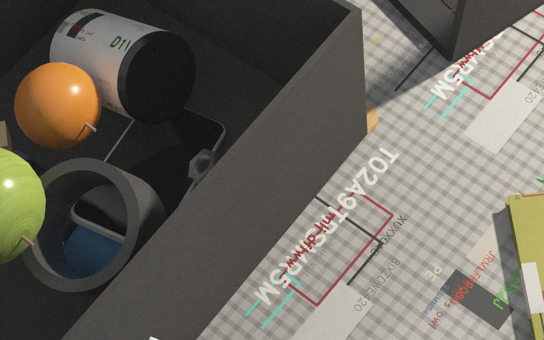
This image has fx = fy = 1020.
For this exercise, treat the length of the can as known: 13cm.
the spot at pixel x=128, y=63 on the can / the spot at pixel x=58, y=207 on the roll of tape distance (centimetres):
12
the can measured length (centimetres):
13
